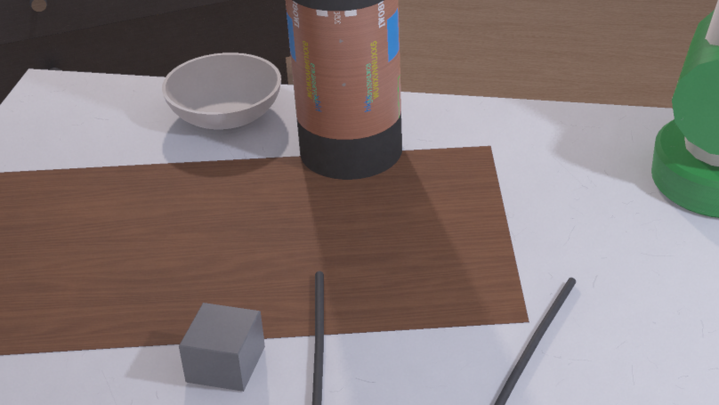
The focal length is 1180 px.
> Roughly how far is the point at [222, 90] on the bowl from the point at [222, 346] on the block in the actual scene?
About 37.4cm.
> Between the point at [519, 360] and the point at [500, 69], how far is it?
They're about 208.1cm apart.
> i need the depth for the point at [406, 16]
I'd estimate 305.3cm.
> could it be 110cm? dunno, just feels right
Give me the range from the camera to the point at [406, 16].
Roughly 305.3cm from the viewpoint.
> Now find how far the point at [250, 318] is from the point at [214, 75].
They're about 36cm apart.
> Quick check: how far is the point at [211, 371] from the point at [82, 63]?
~145.7cm
